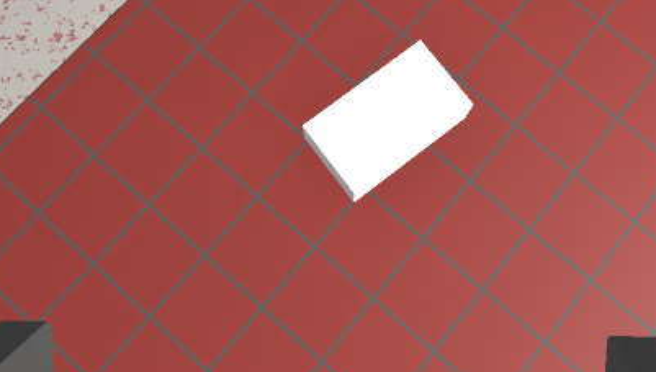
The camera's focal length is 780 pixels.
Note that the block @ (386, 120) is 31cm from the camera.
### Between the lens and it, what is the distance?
31cm.

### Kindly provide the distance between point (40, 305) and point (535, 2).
24.4cm.

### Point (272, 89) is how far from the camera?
33.6cm.

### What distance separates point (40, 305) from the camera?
32.2cm.

